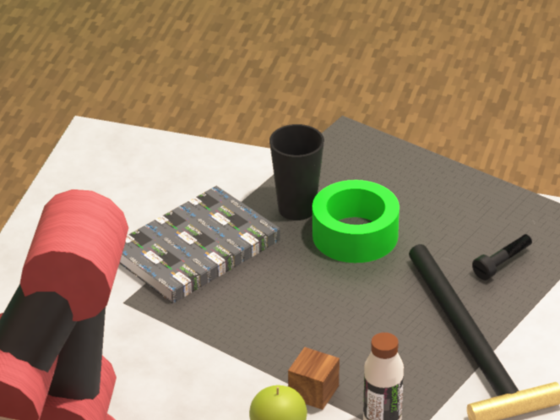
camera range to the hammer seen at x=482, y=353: 7.6 feet.
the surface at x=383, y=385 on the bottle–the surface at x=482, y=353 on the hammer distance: 0.6 feet.
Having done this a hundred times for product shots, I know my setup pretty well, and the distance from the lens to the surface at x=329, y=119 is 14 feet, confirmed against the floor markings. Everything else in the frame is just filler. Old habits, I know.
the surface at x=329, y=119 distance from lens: 14 feet.
